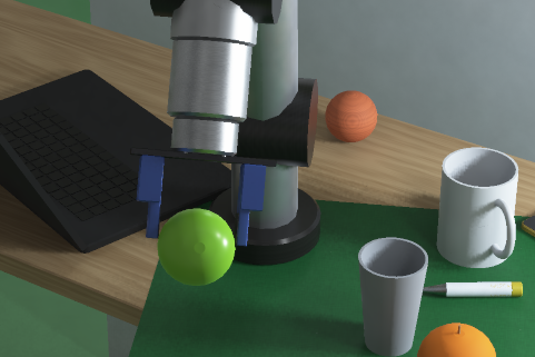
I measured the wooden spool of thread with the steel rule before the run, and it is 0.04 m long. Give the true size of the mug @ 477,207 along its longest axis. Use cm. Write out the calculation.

Distance from the camera ≈ 203.5 cm
Endpoints: (475, 267), (479, 148)
Size in the image = √((479 − 475)² + (267 − 148)²) = 119 px
Focal length ≈ 1760 px
Real size = distance from the camera × size in the image ÷ focal length = 203.5 × 119 ÷ 1760 = 13.8 cm
